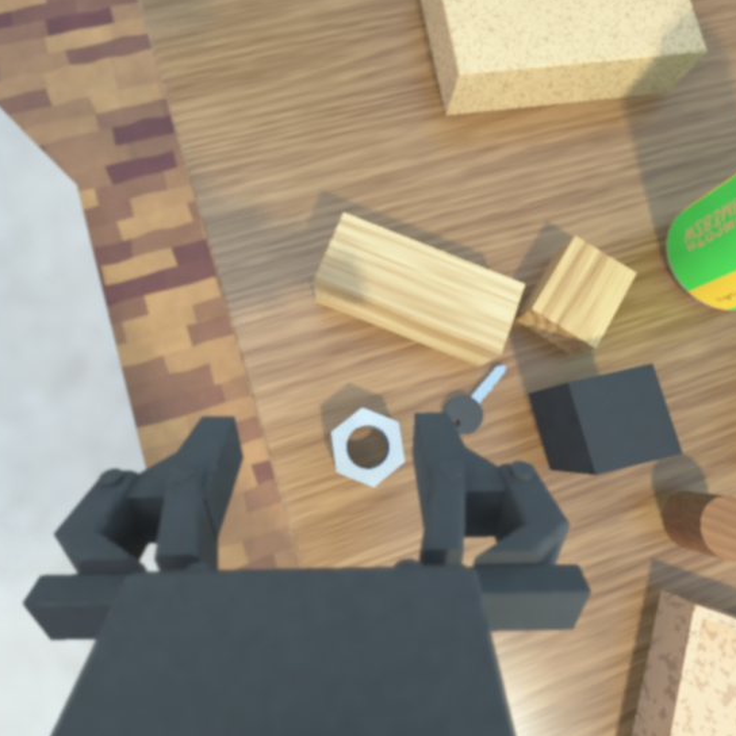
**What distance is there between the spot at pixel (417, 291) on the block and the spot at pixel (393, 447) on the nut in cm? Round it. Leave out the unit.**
7

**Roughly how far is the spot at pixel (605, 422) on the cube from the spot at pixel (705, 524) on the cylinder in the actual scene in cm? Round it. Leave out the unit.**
7

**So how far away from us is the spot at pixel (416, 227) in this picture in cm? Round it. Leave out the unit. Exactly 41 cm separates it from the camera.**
41

